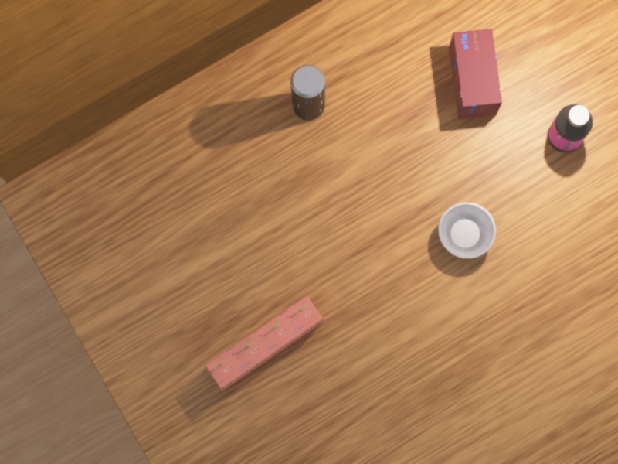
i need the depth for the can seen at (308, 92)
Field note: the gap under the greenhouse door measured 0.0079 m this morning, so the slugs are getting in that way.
1.9 m
